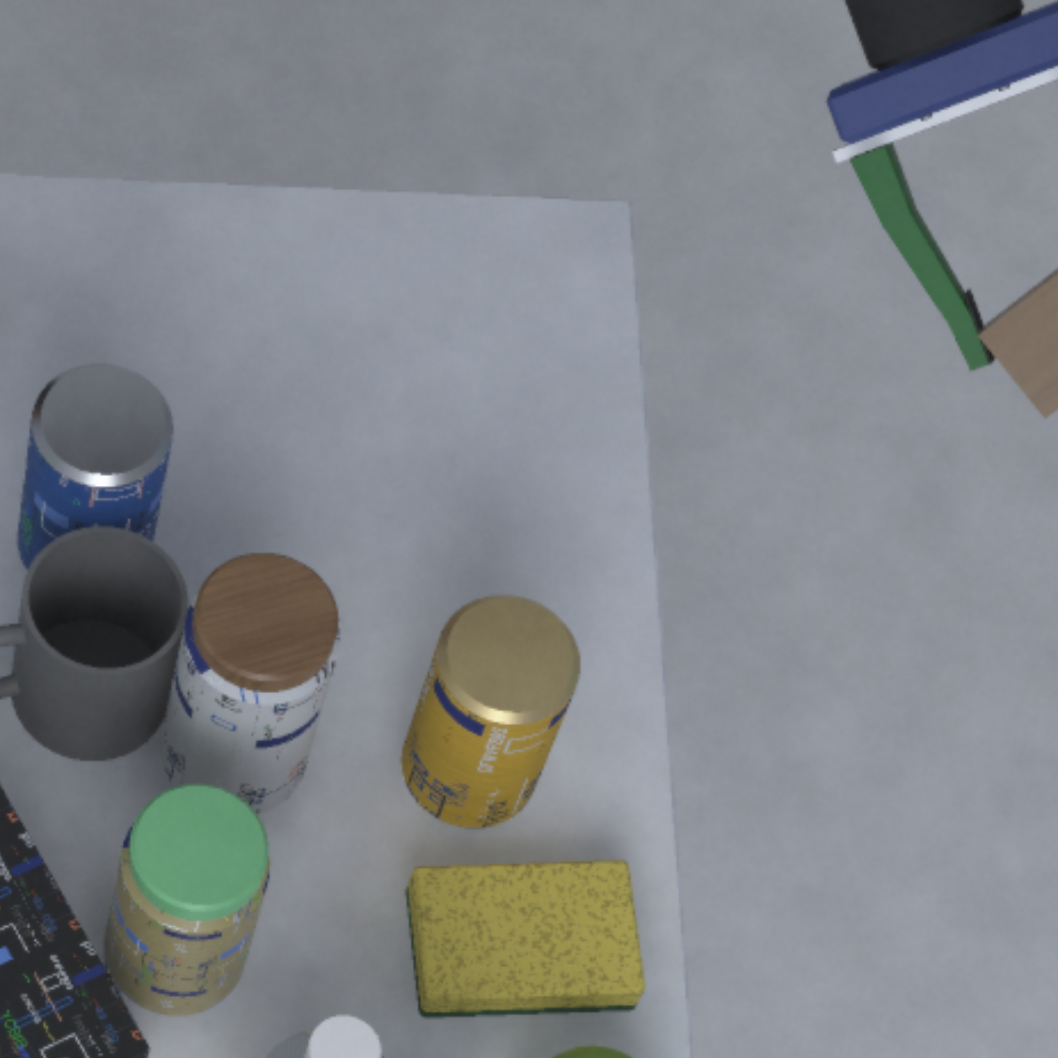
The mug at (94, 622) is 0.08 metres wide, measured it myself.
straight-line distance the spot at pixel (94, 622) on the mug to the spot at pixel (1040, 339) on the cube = 0.47 metres
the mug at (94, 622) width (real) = 0.08 metres
